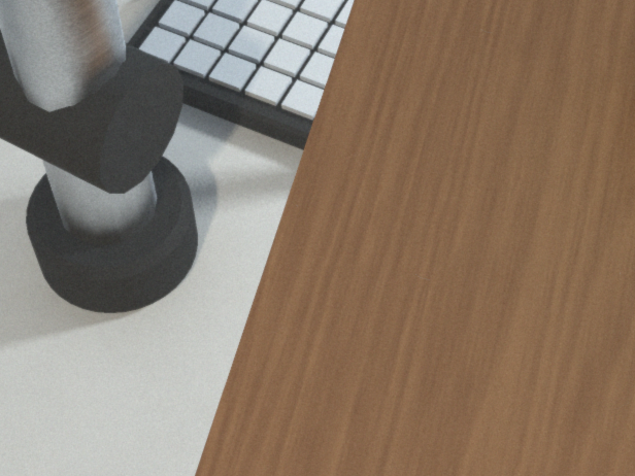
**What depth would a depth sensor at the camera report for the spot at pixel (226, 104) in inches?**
24.7

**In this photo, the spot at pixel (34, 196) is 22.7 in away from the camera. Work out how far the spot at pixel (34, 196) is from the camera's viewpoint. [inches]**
22.7

